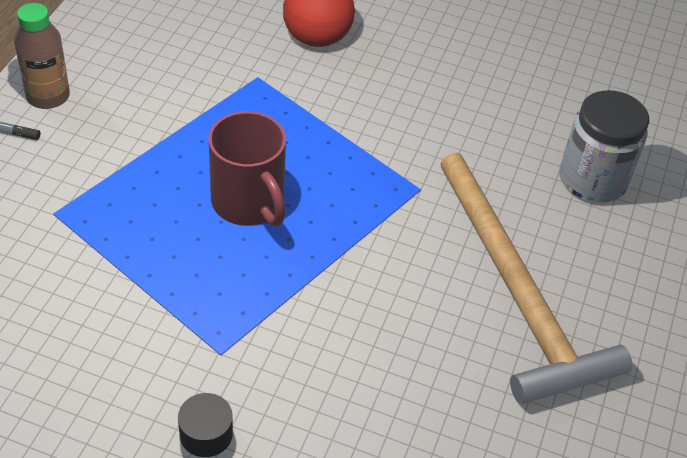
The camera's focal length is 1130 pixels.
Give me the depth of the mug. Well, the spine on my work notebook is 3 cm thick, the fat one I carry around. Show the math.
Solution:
Physical size ≈ 11.2 cm
Endpoints: (246, 224), (247, 111)
Apparent size = √((247 − 246)² + (224 − 111)²) = 113 px
Distance from the camera = focal length × physical size ÷ apparent size = 1130 × 11.2 ÷ 113 = 112.0 cm
